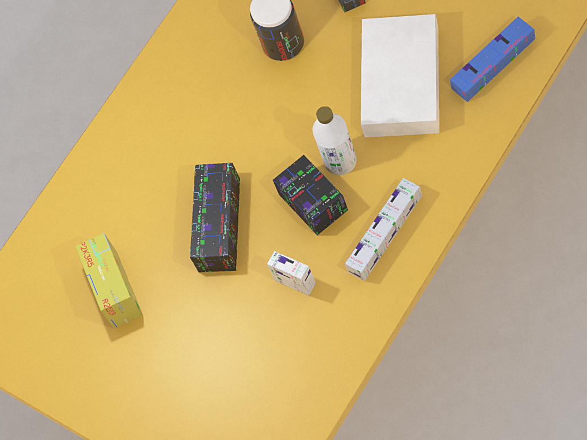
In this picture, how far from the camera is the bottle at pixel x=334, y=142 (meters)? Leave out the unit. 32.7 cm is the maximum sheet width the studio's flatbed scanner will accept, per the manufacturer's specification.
3.14
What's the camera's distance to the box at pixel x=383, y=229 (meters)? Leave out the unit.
3.15
